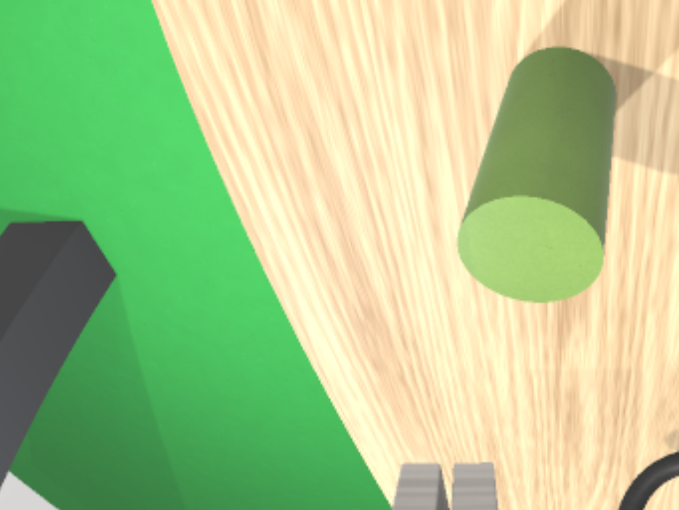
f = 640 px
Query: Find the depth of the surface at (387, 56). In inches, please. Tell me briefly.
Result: Looks like 6.3 in.
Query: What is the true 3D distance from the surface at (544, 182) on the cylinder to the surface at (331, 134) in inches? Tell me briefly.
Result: I'd say 3.6 in.
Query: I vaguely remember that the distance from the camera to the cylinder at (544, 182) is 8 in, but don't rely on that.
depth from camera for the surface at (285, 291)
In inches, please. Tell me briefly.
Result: 9.8 in, roughly.
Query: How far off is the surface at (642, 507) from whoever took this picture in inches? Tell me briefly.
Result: That's 8.4 in.
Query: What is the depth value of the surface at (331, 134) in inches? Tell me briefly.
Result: Estimated at 7.3 in.
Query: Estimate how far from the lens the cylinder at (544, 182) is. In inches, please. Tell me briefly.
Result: Its depth is about 4.2 in.
